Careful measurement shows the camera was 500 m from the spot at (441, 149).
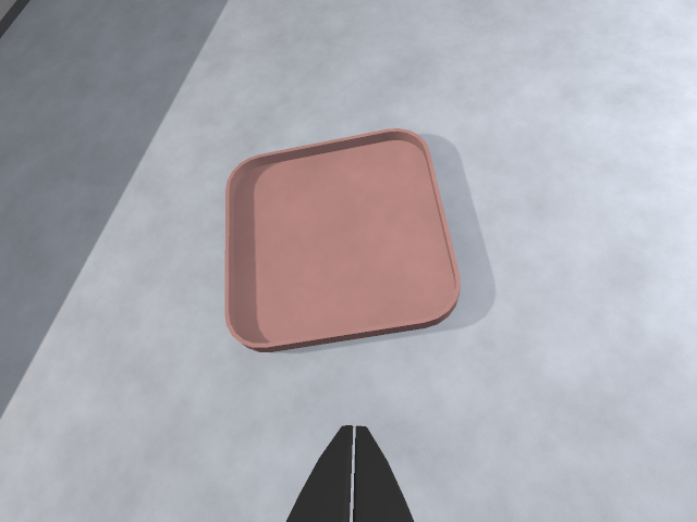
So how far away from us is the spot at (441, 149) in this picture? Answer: It looks closer to 502 mm, so I'd double-check that 500 m.
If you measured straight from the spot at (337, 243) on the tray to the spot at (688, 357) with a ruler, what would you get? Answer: 320 mm
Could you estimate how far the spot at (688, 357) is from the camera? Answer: 376 mm
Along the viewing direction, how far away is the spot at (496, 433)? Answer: 374 mm
